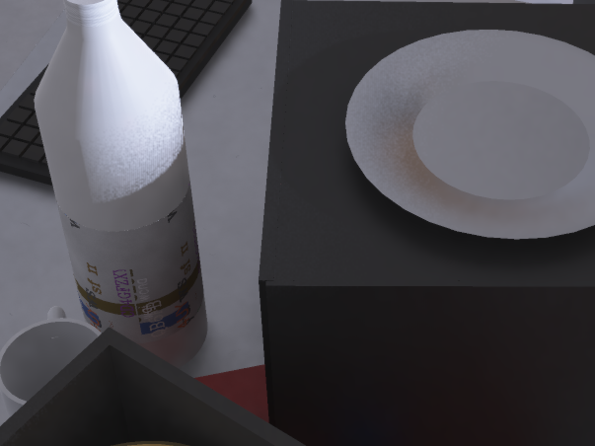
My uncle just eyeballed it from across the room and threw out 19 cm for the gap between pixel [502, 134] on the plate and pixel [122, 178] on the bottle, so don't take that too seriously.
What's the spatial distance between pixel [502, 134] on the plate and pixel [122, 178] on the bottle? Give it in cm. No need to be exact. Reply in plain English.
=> Straight line: 24 cm.
